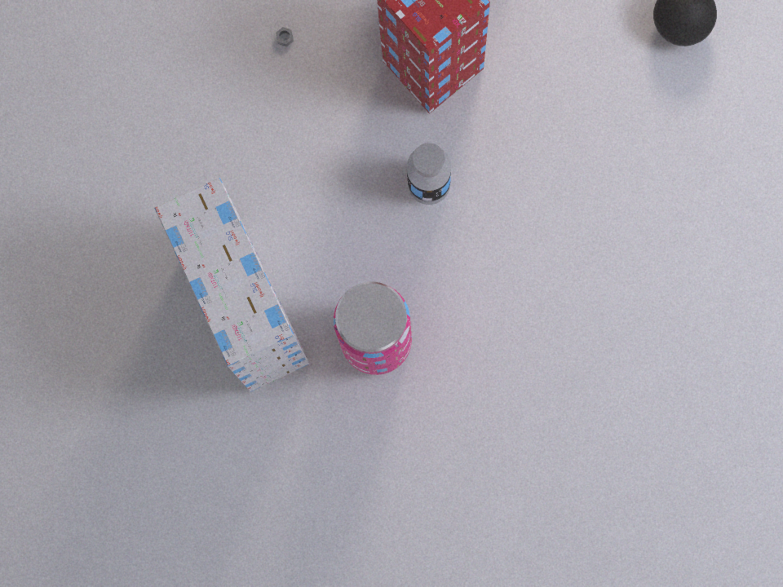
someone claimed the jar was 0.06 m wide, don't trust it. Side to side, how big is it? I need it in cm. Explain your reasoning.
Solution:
Depth ≈ 154.0 cm
Opposite edges: (339, 339), (410, 316)
Span in pixels = √((410 - 339)² + (339 - 316)²) = 75 px
Focal length ≈ 1730 px
Real span = depth × span in pixels / focal length = 154.0 × 75 / 1730 = 6.7 cm
